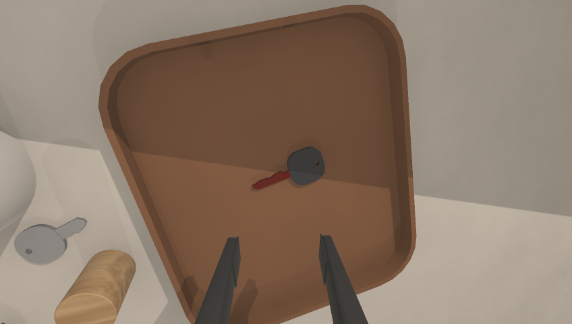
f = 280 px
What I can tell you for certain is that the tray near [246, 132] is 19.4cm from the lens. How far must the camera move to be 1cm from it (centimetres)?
That comes to 18.4cm.

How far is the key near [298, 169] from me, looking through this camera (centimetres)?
It's 20.7cm away.

